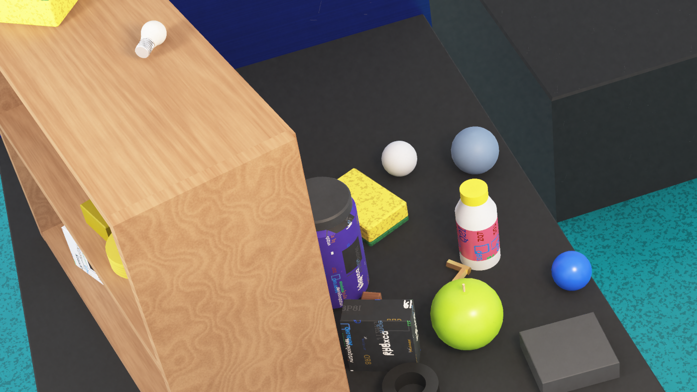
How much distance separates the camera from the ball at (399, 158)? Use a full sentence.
The distance between the lens and the ball at (399, 158) is 160 cm.
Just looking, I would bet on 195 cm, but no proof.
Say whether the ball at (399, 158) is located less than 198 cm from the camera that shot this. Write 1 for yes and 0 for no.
1
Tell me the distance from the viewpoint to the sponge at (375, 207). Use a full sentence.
The sponge at (375, 207) is at a depth of 155 cm.
